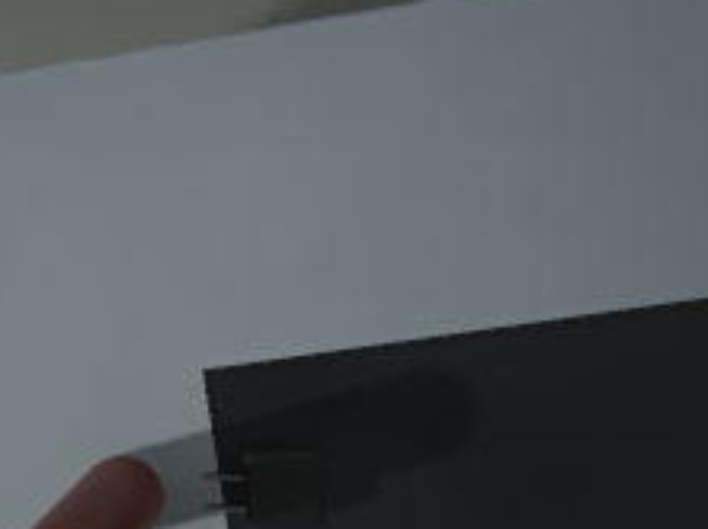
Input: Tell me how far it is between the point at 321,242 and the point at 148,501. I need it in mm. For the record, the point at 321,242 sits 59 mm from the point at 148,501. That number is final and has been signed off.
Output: Straight line: 59 mm.
